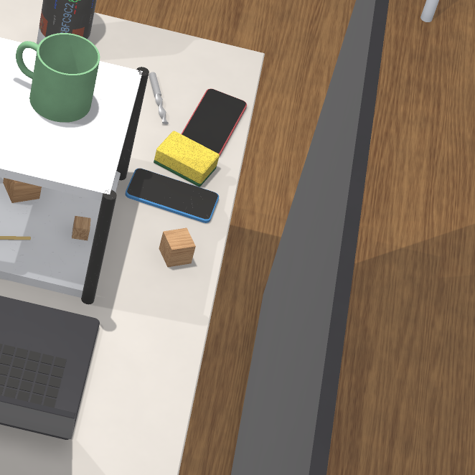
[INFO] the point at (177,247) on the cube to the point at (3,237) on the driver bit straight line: 0.27 meters
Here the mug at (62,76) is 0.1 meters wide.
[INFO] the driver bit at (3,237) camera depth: 2.73 meters
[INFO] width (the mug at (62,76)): 0.1 meters
